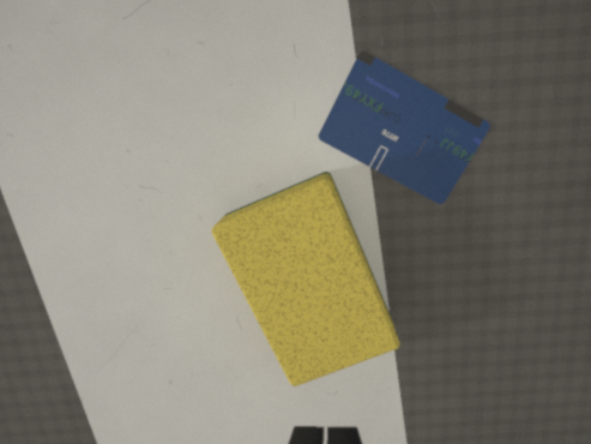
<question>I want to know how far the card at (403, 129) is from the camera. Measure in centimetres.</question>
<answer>approx. 24.9 cm</answer>
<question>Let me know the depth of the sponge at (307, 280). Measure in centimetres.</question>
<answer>approx. 24.1 cm</answer>
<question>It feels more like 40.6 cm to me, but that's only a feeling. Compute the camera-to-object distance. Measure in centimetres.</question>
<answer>approx. 24.1 cm</answer>
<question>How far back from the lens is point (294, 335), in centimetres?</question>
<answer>approx. 25 cm</answer>
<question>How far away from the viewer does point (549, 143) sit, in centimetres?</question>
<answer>approx. 24.5 cm</answer>
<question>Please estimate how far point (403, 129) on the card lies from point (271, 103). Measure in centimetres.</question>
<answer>approx. 7.7 cm</answer>
